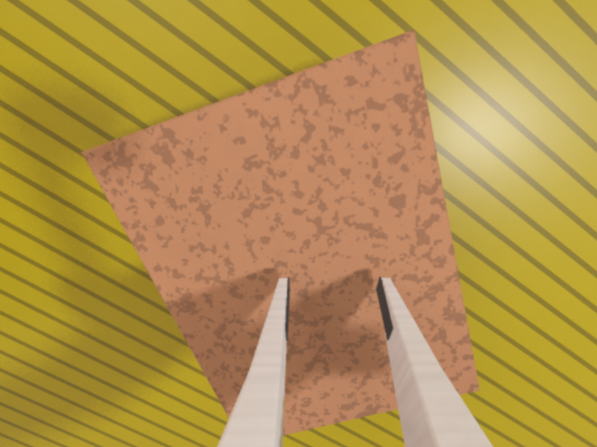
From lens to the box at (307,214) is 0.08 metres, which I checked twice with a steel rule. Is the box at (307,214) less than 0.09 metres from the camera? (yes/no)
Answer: yes
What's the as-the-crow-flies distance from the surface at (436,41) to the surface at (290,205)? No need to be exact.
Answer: 0.08 metres
